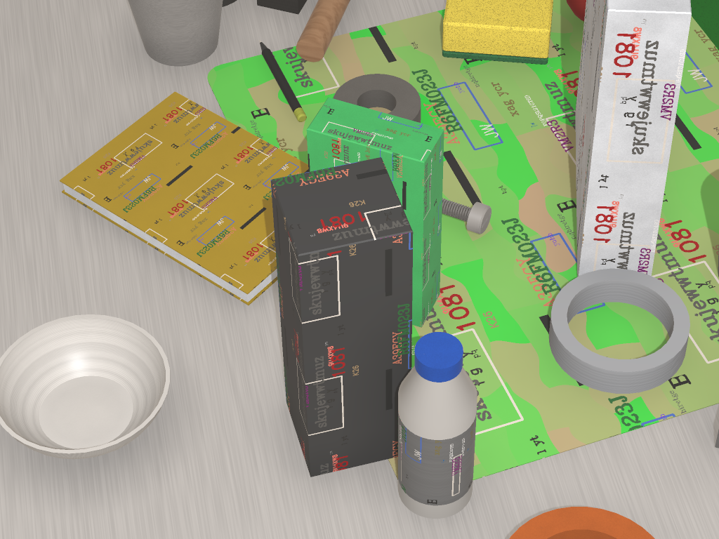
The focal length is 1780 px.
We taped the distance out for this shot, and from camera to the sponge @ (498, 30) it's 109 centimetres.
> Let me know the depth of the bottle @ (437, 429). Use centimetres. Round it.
Depth: 82 centimetres.
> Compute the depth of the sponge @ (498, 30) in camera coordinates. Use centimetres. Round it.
That's 109 centimetres.
